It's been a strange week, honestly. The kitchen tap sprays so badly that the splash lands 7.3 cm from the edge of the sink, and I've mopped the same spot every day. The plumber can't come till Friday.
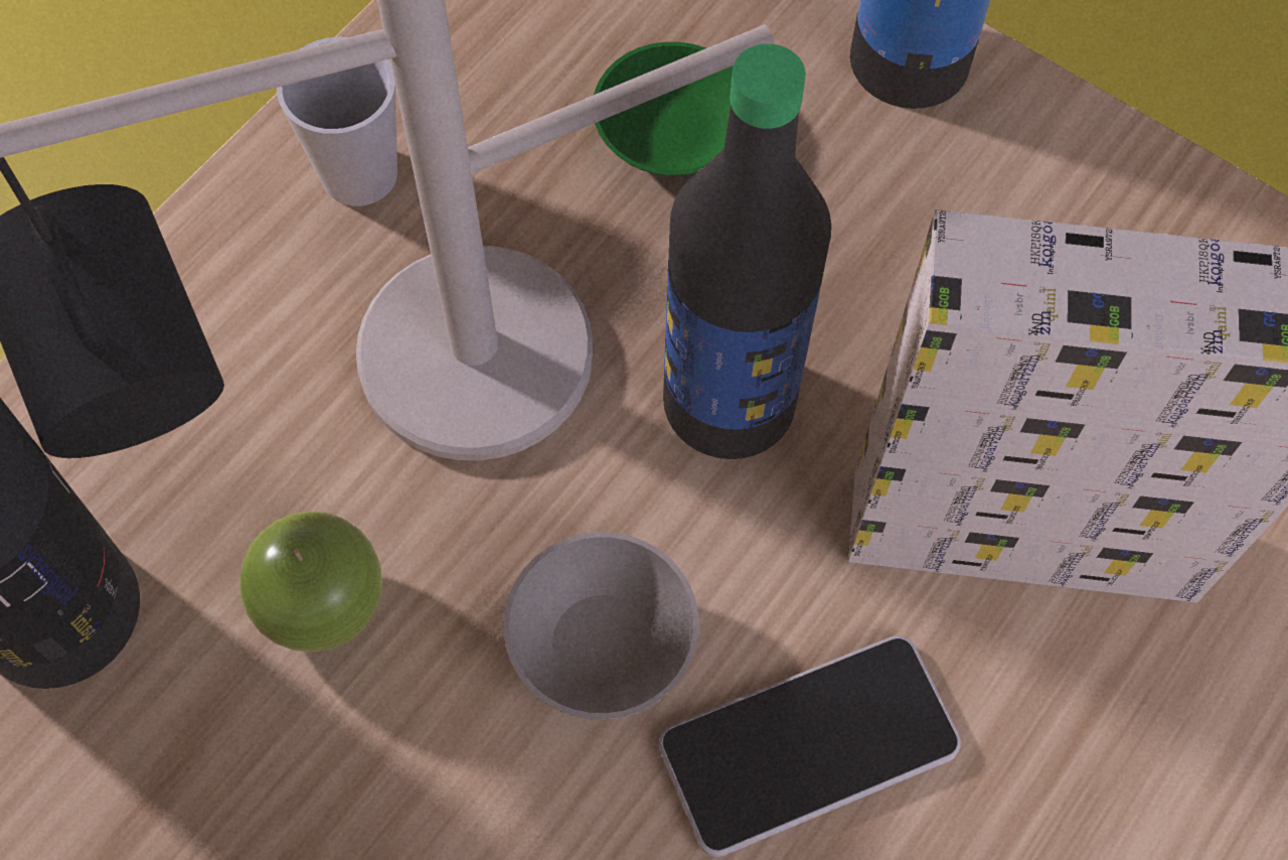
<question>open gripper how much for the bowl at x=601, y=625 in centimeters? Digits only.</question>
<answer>9.9</answer>
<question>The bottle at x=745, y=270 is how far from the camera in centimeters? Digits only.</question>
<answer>75.7</answer>
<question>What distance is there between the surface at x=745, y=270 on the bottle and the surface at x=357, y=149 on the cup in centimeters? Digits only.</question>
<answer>29</answer>
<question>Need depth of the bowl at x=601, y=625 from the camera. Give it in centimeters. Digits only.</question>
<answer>88.9</answer>
